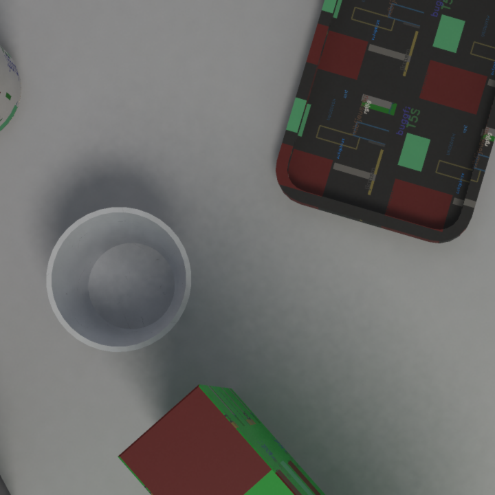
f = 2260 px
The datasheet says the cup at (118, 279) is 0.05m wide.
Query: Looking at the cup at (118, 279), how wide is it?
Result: 0.05m
